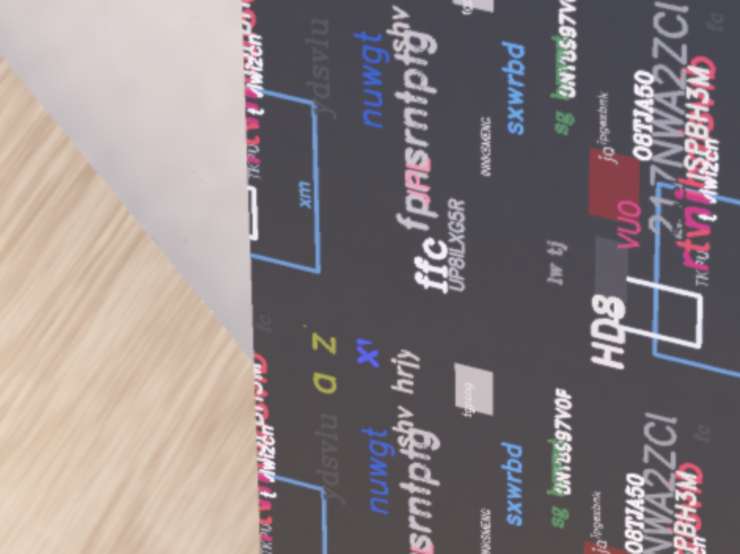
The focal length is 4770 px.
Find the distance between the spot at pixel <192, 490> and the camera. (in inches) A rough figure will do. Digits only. 33
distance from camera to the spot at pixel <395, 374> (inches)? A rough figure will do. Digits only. 20
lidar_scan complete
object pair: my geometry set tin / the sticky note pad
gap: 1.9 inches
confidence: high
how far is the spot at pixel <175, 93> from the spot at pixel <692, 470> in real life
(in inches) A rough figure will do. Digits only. 14
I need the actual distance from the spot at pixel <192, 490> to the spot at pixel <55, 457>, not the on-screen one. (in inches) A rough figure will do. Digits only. 1
